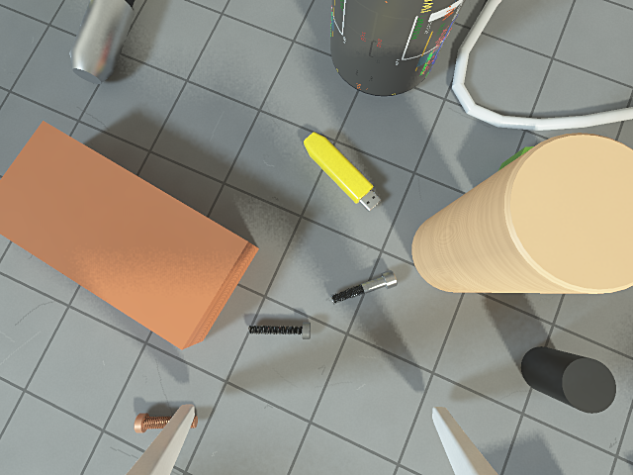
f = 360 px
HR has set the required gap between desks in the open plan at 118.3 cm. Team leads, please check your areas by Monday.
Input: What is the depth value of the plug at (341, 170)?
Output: 16.7 cm
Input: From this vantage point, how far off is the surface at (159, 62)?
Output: 18.6 cm
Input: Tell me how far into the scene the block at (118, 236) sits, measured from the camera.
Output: 14.7 cm
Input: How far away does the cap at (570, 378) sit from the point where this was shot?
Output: 13.4 cm
